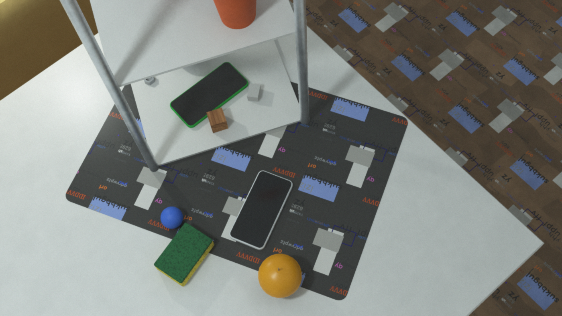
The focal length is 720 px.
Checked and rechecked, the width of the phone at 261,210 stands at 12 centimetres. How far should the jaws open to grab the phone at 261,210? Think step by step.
Physical size = 12.0 cm (given)
So the width is 12.0 cm.
